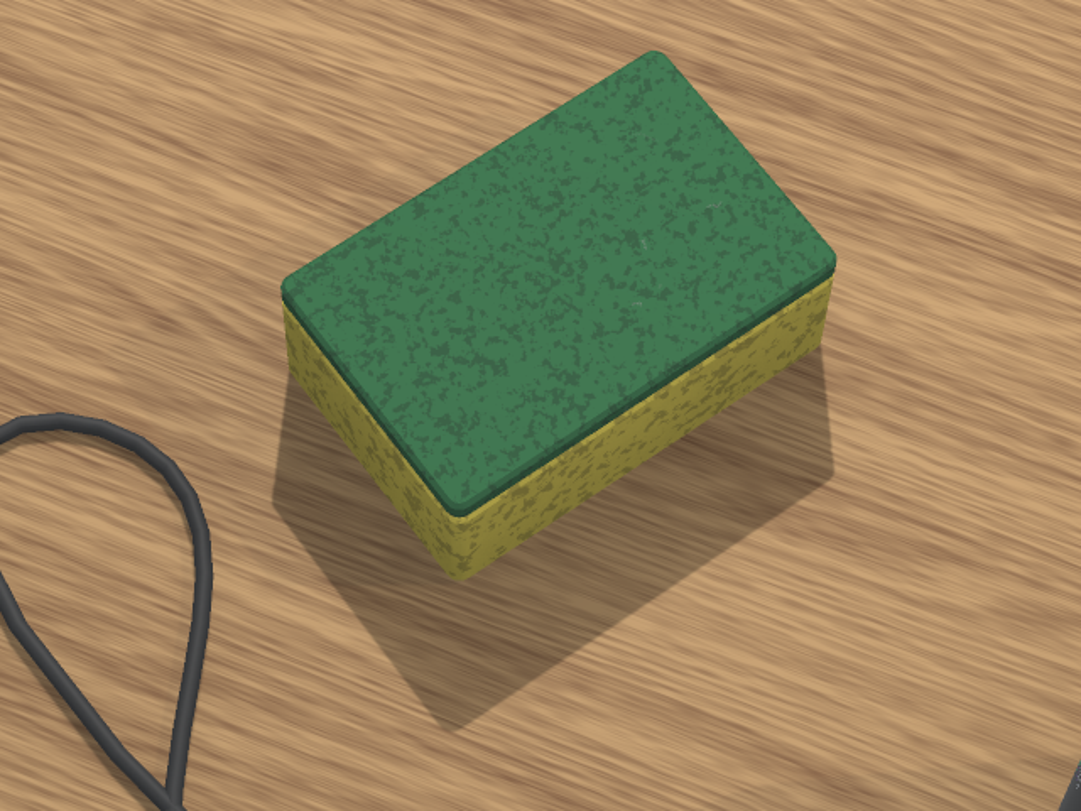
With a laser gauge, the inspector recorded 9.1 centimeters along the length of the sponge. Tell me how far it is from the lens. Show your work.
Actual size = 9.1 cm (from the question)
Opposite edges: (348, 447), (763, 172)
Size in pixels = √((763 − 348)² + (447 − 172)²) = 498 px
Focal length ≈ 3600 px
Depth = focal length × actual size ÷ size in pixels = 3600 × 9.1 ÷ 498 = 65.8 cm
